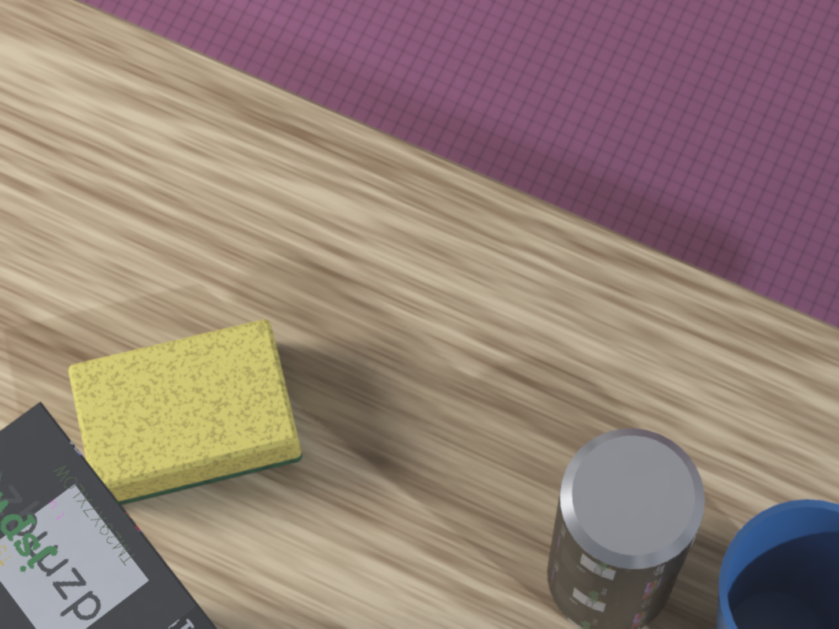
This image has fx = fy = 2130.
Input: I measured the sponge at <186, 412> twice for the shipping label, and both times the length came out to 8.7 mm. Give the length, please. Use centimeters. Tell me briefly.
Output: 8.7 mm can't be right. It looks like about 8.7cm.
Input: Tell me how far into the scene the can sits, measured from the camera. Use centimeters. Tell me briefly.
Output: Roughly 77.2cm.
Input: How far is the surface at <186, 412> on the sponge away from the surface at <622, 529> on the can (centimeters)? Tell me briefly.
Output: roughly 21.5cm
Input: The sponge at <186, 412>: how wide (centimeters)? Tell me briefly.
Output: Around 6.2cm across.
